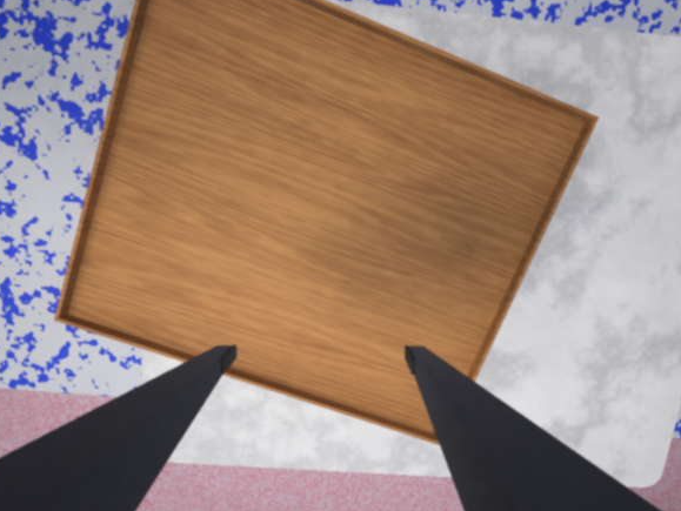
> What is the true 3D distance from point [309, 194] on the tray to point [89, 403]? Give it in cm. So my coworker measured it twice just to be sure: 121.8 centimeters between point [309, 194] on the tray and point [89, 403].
121.8 centimeters
